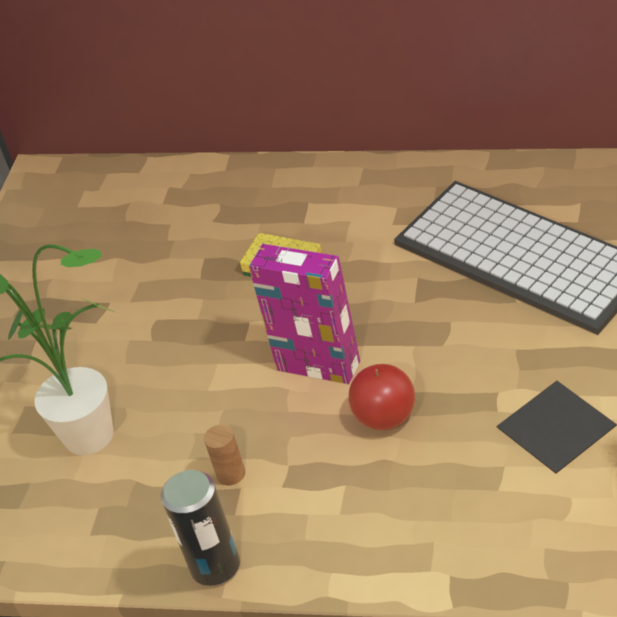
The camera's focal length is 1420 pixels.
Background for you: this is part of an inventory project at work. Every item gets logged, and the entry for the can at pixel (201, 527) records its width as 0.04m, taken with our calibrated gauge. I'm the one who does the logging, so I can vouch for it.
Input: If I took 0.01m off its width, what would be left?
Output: 0.03m
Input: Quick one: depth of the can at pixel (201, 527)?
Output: 1.09m
